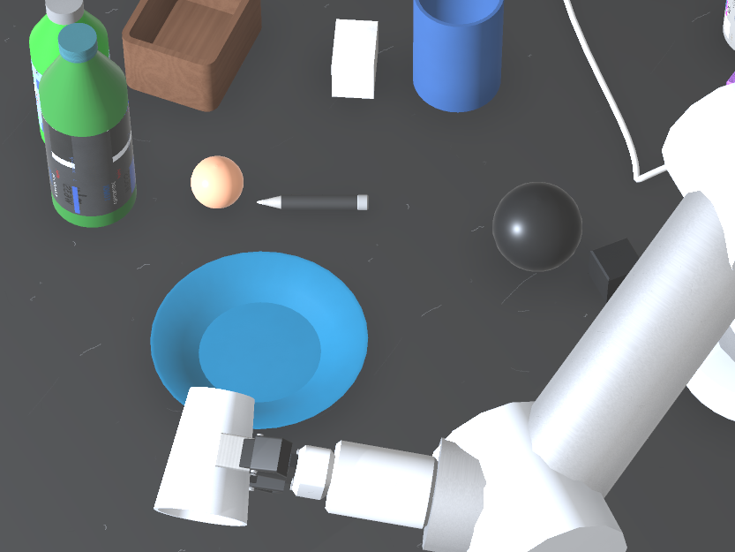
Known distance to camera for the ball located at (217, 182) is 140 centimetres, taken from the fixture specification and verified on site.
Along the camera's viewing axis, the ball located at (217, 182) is 140 centimetres out.
